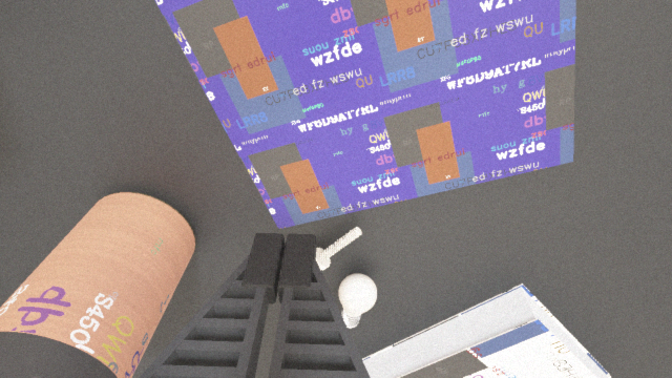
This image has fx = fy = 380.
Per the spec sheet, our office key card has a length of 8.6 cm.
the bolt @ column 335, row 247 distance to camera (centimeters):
24.1
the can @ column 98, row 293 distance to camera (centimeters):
17.5
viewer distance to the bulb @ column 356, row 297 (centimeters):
24.6
